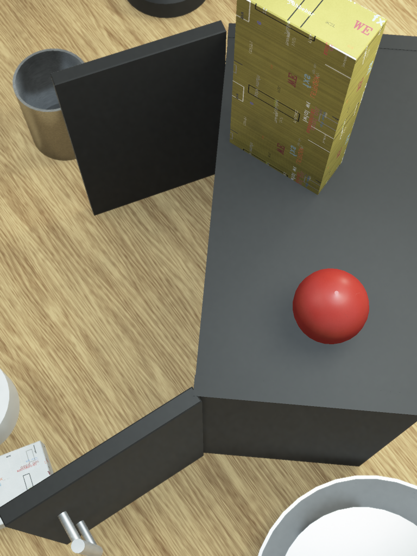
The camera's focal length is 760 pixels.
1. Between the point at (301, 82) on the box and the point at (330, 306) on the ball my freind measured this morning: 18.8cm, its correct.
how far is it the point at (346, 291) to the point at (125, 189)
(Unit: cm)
Approximately 49.2cm.
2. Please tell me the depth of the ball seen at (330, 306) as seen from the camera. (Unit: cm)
Approximately 64.5cm.
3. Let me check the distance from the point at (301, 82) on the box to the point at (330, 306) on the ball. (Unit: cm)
18.8cm.
